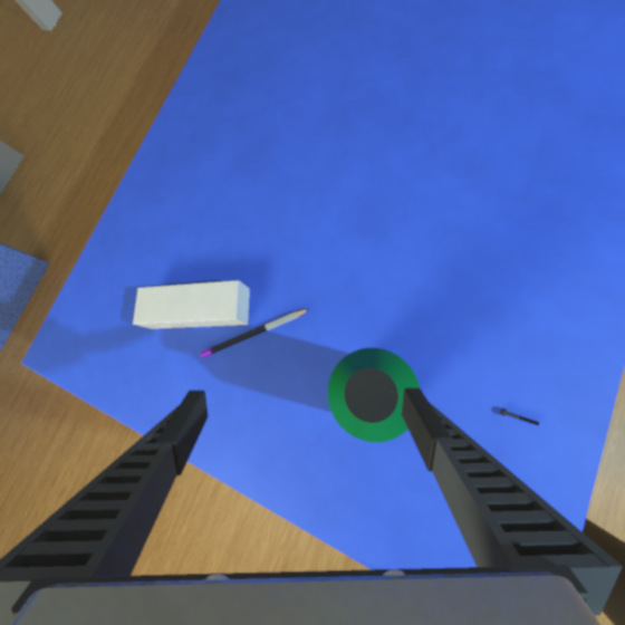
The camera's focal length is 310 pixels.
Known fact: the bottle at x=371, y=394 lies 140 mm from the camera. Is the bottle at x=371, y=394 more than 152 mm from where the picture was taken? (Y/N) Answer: N
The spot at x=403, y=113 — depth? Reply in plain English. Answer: The depth is 337 mm.
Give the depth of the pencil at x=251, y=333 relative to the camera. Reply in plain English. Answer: The camera is 306 mm from the pencil at x=251, y=333.
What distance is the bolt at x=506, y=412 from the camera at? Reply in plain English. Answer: Depth: 246 mm.
